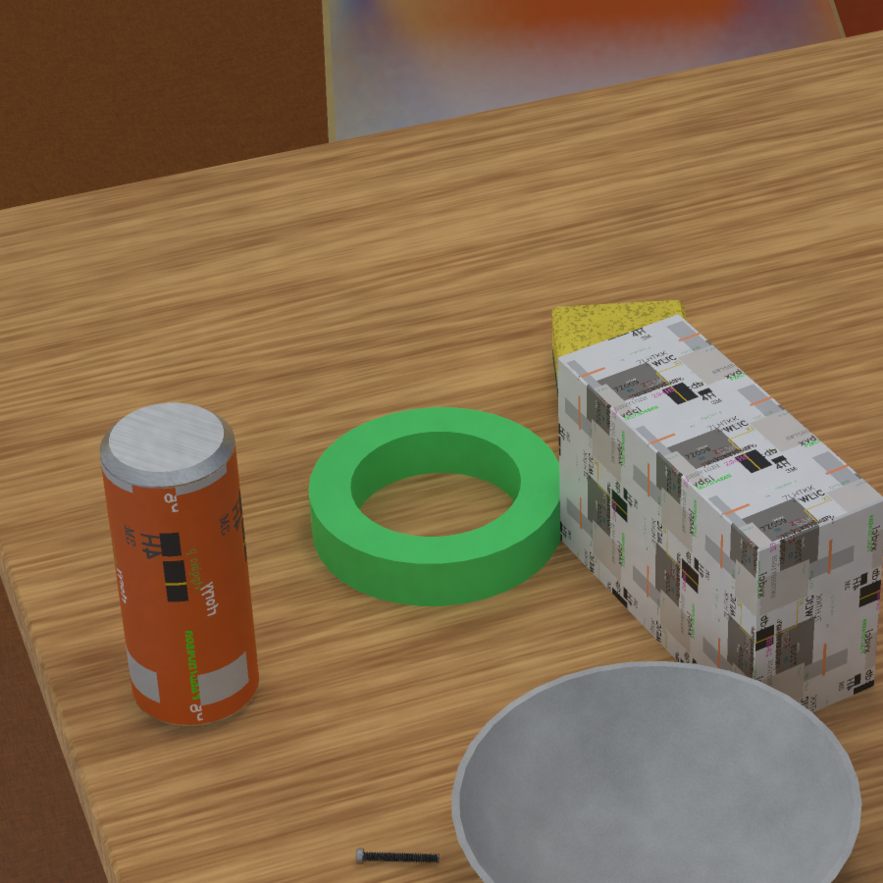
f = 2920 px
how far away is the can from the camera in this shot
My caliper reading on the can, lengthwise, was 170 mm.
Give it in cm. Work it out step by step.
Real size: about 17.0 cm (given)
Edges: (163, 403), (195, 726)
Size in the image = sqrt((195 - 163)^2 + (726 - 403)^2) = 325 px
Distance = focal length * real size / size in the image = 2920 * 17.0 / 325 = 152.7 cm
